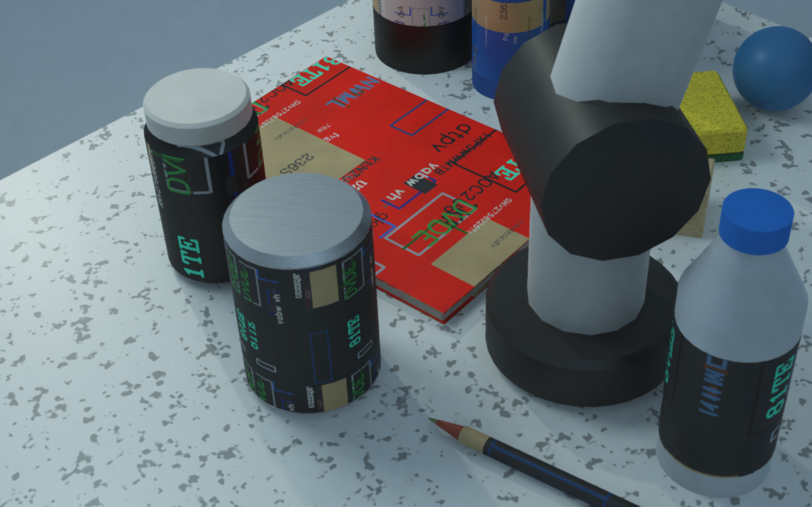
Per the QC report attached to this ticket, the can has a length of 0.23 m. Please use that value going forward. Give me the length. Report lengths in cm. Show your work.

True size = 23.0 cm (given)
There's nothing to calculate: the length is 23.0 cm.
